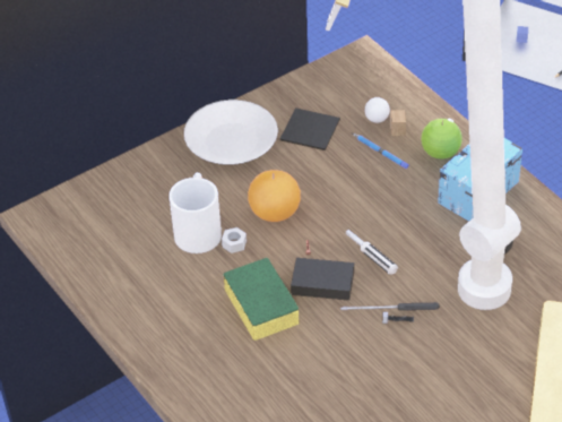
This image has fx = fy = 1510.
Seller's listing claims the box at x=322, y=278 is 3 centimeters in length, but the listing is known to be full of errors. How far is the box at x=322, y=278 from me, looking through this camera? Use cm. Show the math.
Physical span ≈ 8.7 cm
Edges: (292, 276), (352, 281)
Span in pixels = √((352 - 292)² + (281 - 276)²) = 60 px
Distance = focal length × physical span / span in pixels = 1510 × 8.7 / 60 = 218.9 cm
